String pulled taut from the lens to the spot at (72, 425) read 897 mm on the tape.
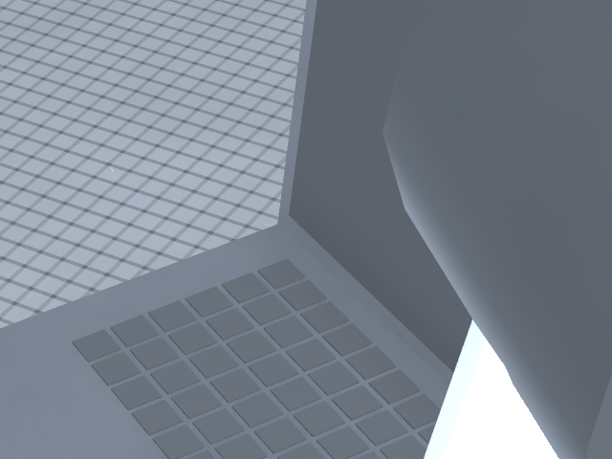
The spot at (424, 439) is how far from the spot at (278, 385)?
71 mm
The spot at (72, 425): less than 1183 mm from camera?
yes
